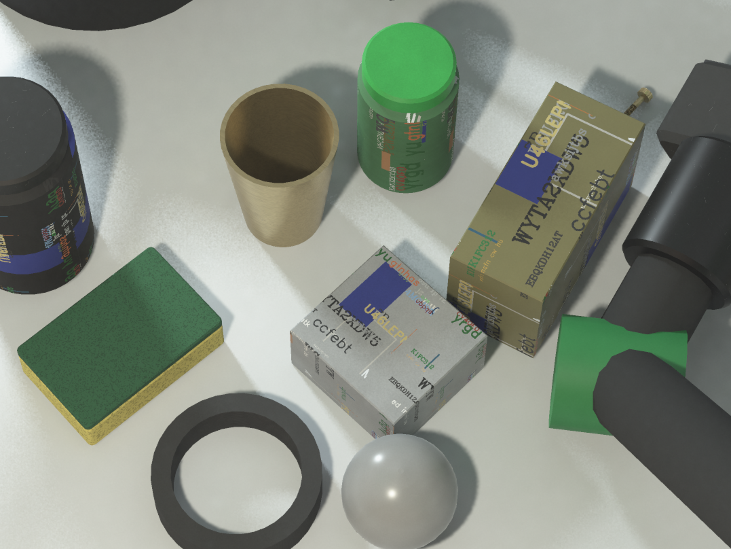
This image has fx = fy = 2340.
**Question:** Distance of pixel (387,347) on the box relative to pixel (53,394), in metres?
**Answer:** about 0.2 m

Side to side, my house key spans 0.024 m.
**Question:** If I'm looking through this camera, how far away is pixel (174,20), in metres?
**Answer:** about 1.51 m

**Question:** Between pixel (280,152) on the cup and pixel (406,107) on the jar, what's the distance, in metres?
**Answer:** about 0.11 m

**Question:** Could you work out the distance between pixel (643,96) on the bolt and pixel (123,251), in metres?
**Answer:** about 0.34 m

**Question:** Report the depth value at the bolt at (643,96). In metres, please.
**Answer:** about 1.48 m

